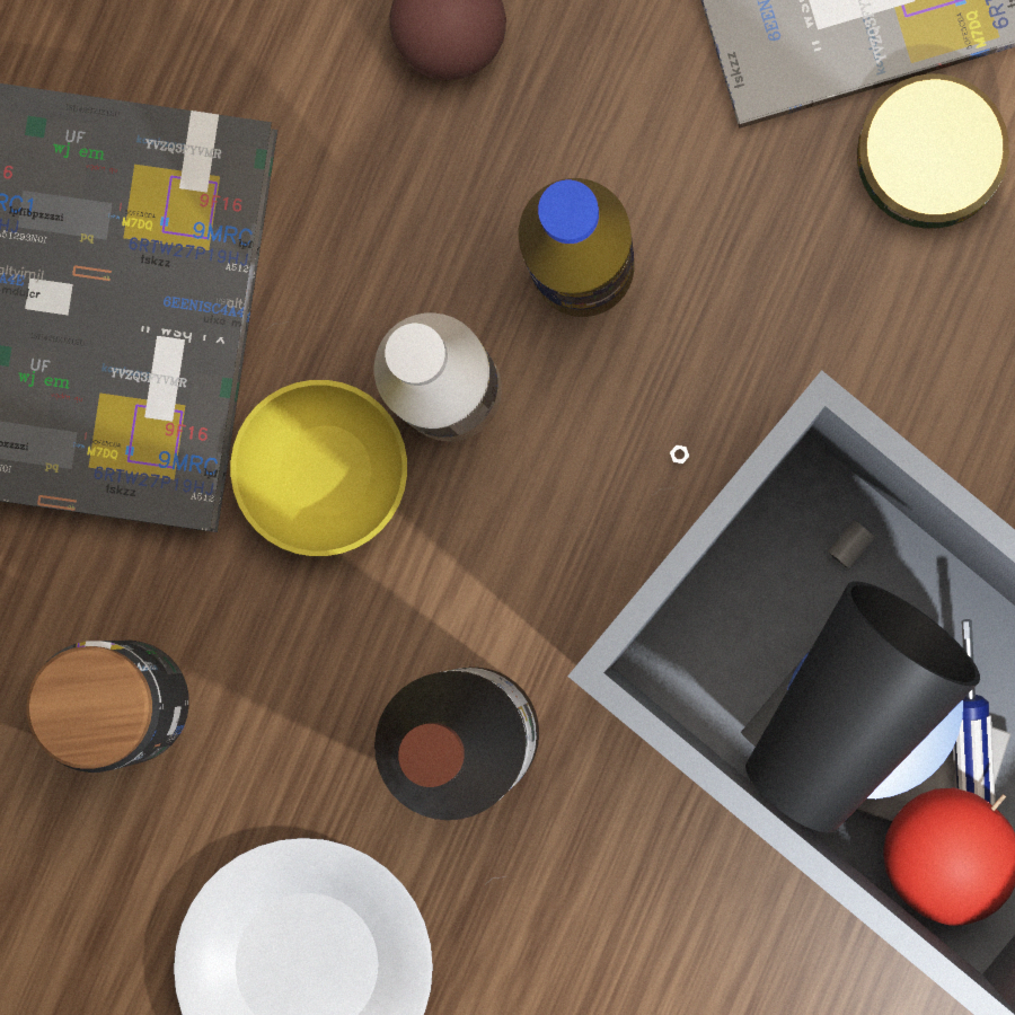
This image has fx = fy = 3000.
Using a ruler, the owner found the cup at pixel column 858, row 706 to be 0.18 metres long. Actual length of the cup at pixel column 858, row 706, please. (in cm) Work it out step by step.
Physical size ≈ 18.0 cm (from the question)
Answer: 18.0 cm
